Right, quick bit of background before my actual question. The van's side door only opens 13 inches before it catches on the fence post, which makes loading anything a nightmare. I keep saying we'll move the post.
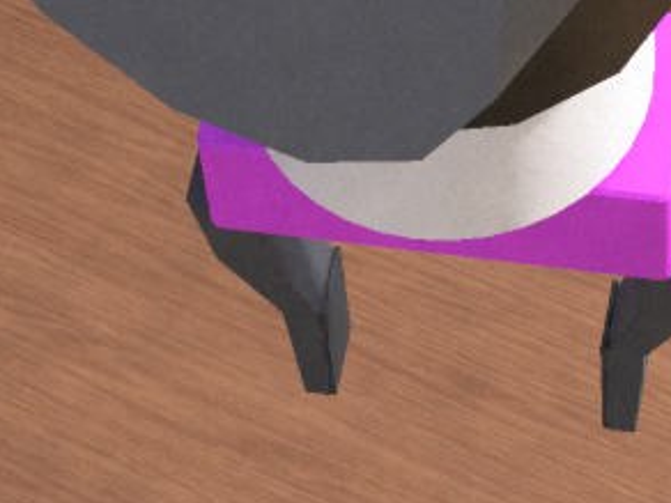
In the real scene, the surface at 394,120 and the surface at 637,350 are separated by 7 inches, point to point.
